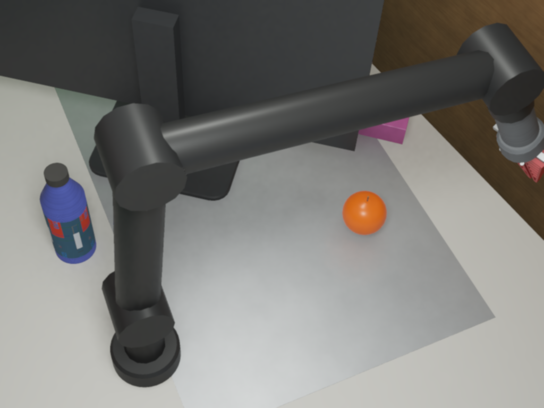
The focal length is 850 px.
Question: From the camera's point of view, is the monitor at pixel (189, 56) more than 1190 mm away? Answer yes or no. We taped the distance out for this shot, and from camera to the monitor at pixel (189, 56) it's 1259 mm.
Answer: yes

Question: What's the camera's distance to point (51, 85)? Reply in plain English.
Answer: That's 1393 mm.

